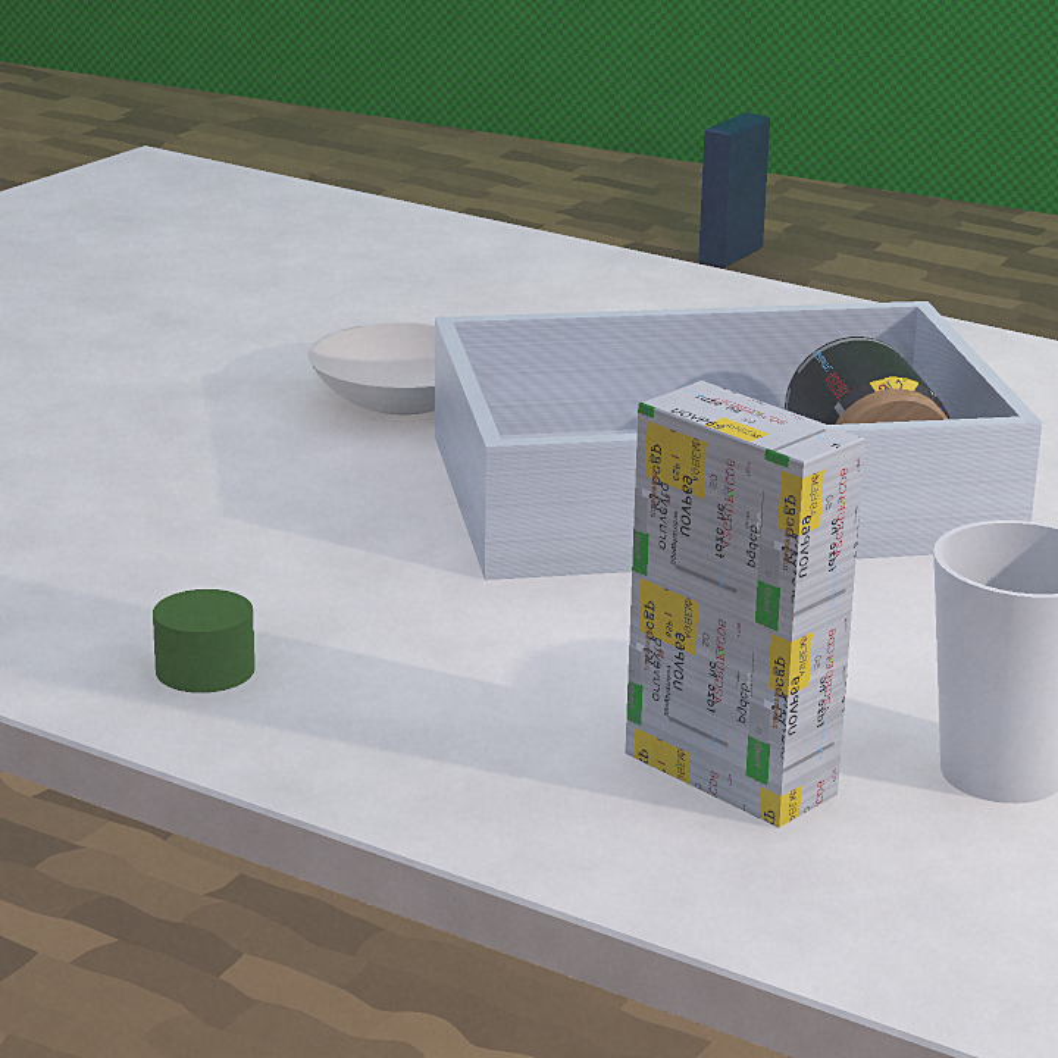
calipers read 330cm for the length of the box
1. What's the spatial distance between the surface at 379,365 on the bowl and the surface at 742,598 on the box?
56.1cm
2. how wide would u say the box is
10.1cm
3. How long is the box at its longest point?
That 330cm doesn't fit this picture. I'd estimate 17.8cm.
